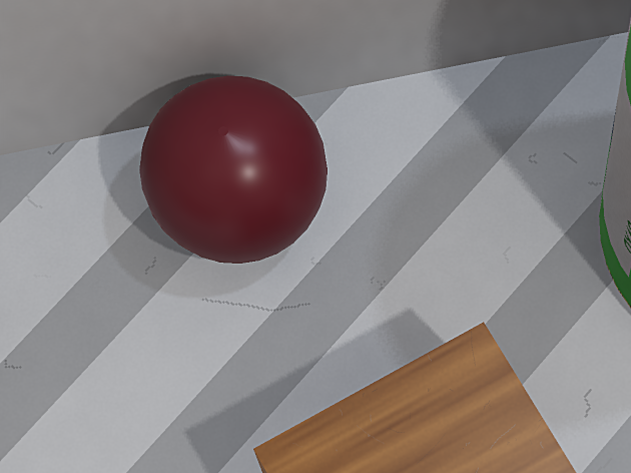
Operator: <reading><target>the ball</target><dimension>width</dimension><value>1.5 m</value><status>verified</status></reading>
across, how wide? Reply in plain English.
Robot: About 1.5 inches, going by the photo. Is 1.5 m a typo?
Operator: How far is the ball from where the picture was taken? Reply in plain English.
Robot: I'd say 16.3 inches.
